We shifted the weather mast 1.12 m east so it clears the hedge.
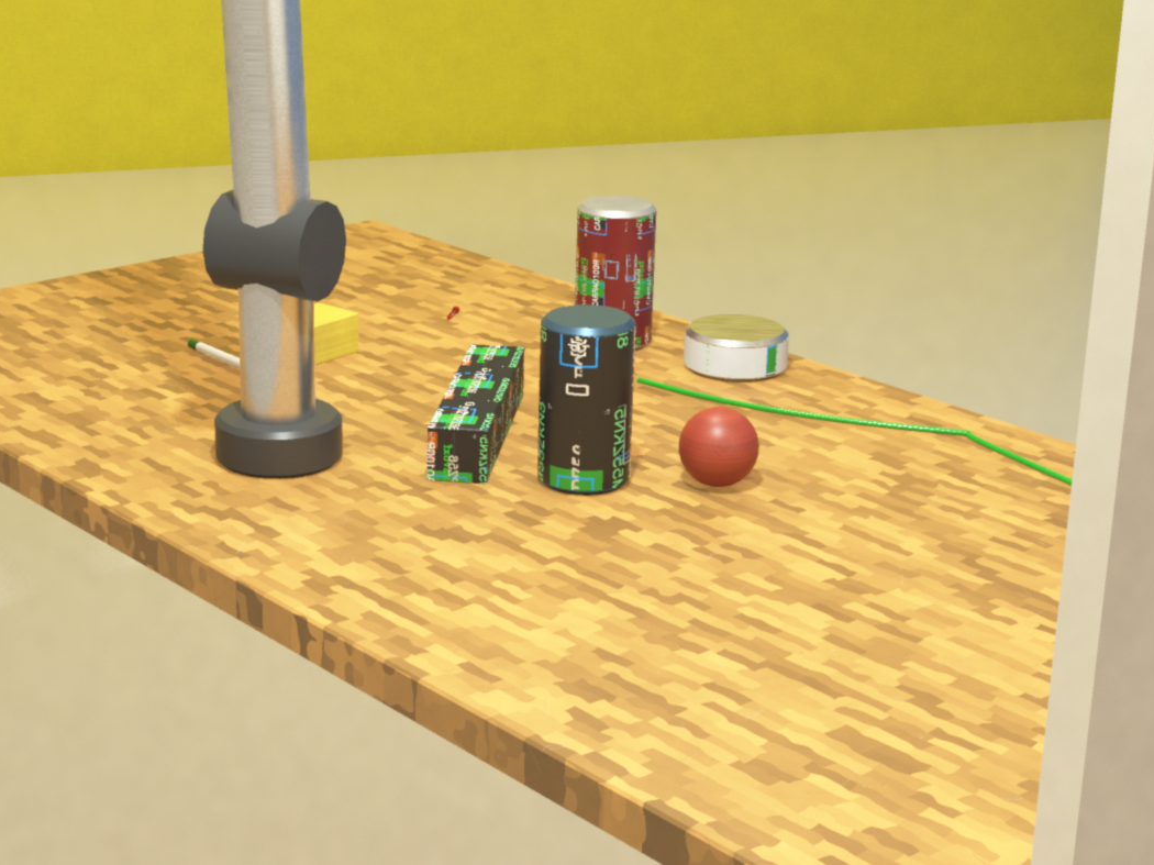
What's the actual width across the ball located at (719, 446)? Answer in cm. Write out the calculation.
Depth: about 154.2 cm
Endpoints: (679, 446), (758, 446)
Apparent span = 758 - 679 = 79 px
Focal length: about 2210 px
Physical span = depth * apparent span / focal length = 154.2 * 79 / 2210 = 5.5 cm
